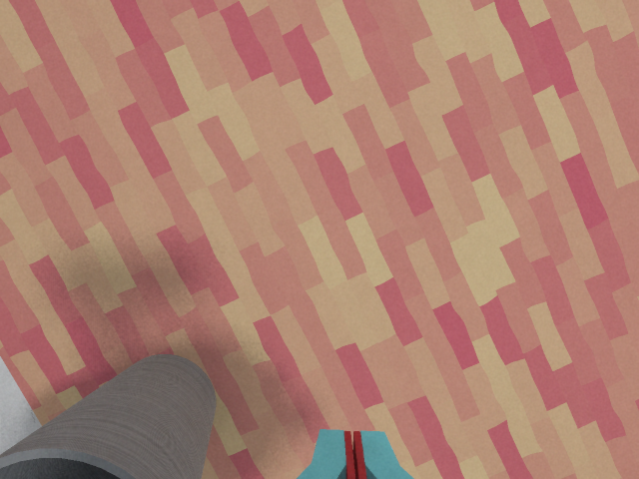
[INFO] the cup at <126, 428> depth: 15.9 centimetres
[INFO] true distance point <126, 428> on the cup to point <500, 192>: 19.7 centimetres
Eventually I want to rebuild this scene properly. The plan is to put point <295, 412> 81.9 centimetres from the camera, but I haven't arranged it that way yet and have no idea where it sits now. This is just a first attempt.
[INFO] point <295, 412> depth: 24.8 centimetres
